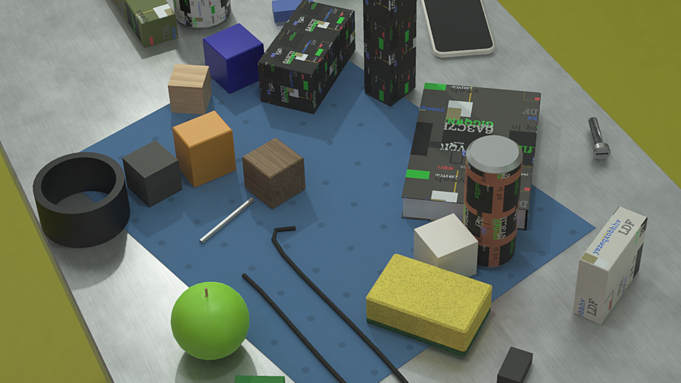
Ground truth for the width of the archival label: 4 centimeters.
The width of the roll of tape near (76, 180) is 9 centimeters.
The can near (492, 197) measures 5 centimeters across.
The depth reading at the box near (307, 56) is 158 centimeters.
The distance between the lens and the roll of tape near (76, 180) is 150 centimeters.
